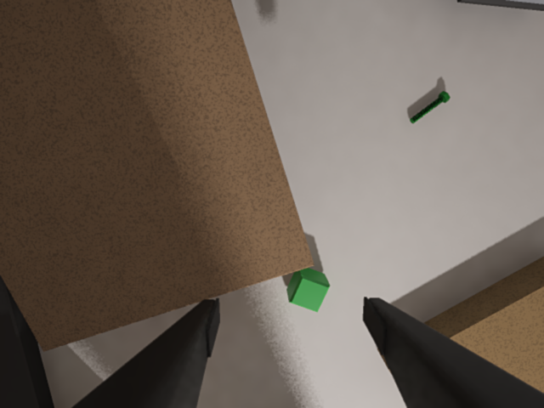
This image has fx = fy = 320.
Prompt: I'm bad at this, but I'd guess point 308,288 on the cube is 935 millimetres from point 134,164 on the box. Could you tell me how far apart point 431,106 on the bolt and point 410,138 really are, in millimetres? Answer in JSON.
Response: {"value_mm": 22}

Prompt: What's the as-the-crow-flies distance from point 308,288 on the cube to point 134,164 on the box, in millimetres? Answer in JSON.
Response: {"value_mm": 125}

